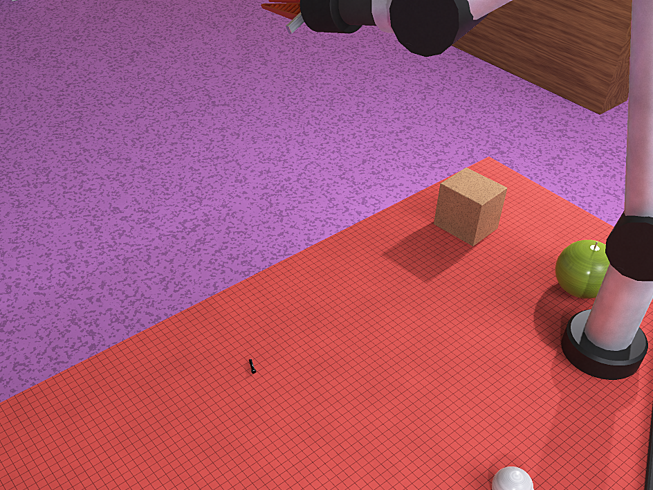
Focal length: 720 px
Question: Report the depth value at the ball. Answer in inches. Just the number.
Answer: 29.3

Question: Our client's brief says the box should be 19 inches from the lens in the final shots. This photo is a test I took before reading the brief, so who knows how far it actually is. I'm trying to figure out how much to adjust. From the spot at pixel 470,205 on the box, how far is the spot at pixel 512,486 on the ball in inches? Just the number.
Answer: 17.9

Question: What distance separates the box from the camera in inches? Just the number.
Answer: 41.2

